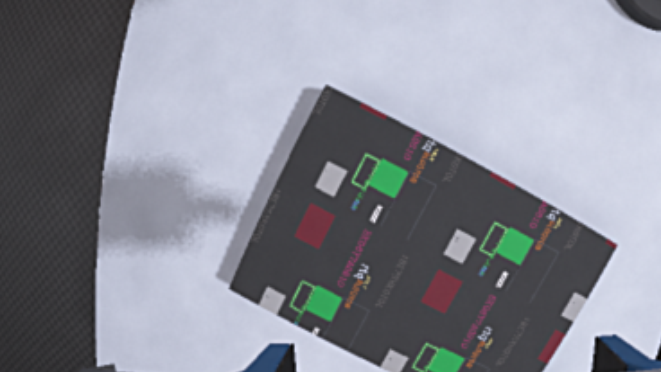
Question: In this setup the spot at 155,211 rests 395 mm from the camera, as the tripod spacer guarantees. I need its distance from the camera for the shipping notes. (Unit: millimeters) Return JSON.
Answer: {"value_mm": 395}

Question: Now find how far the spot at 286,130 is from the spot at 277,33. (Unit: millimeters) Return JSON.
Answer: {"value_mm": 77}

